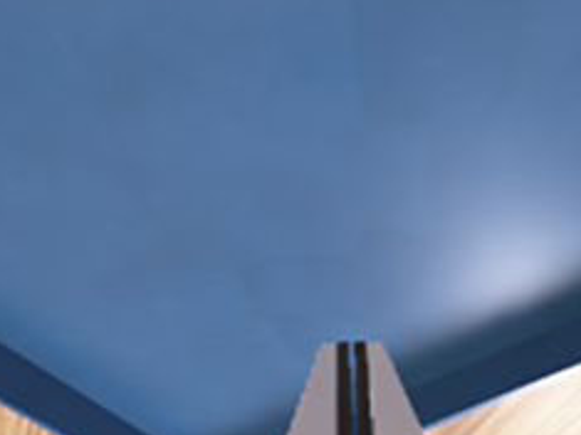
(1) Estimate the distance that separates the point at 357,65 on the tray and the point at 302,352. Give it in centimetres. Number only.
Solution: 10.8
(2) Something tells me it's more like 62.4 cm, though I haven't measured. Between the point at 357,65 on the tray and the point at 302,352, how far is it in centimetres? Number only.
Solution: 10.8
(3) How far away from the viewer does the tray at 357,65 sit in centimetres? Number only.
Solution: 12.3
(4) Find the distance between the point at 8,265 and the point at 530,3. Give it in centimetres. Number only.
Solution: 17.1
